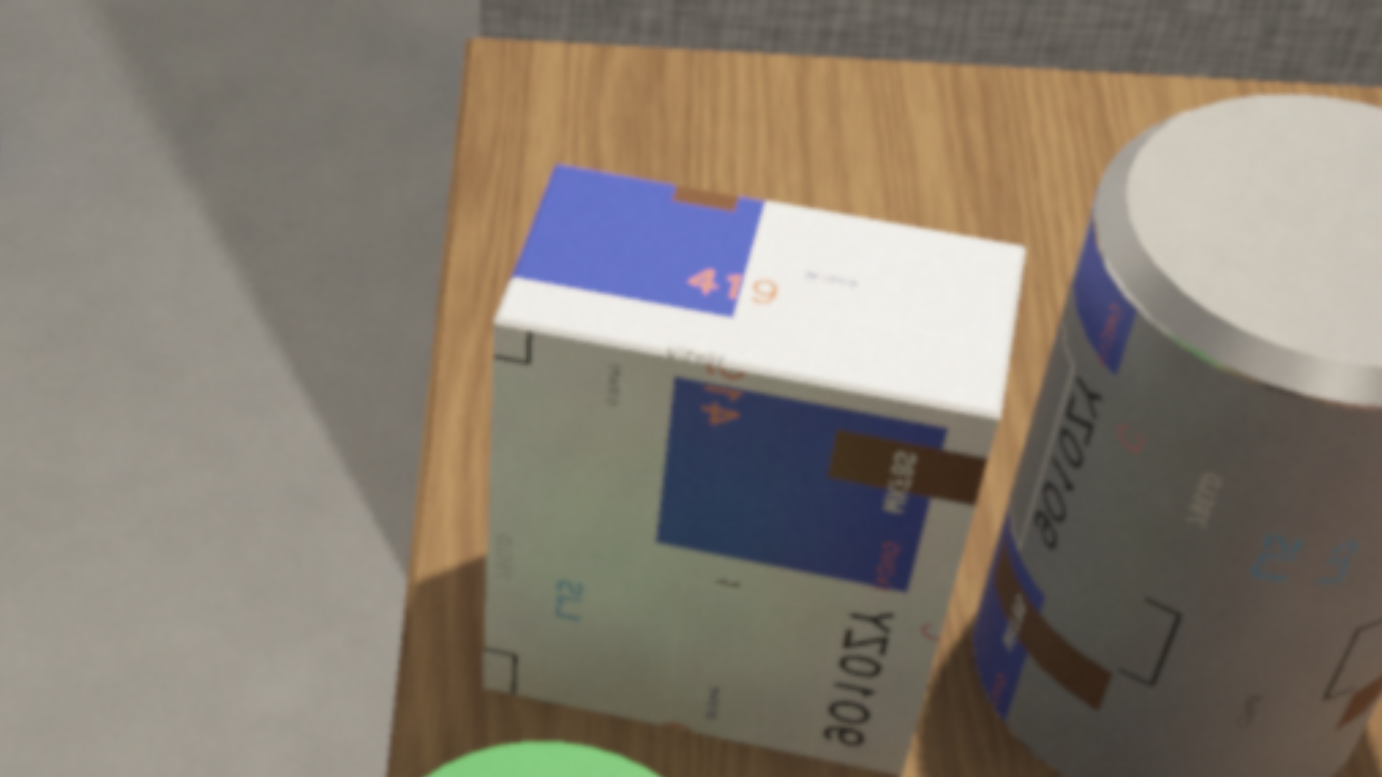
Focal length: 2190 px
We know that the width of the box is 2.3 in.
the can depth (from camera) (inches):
9.7
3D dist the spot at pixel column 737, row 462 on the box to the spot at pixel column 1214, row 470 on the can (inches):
2.1
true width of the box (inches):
2.3
